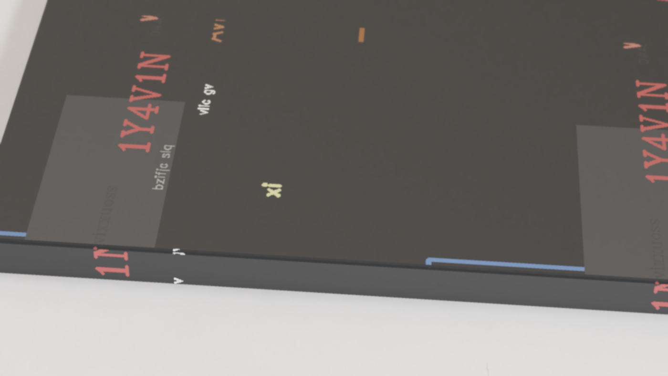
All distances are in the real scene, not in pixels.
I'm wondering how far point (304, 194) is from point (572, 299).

approximately 8.1 cm

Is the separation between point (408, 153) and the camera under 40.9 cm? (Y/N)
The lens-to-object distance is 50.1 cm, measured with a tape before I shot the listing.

N

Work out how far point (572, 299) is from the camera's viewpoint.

approximately 47.1 cm

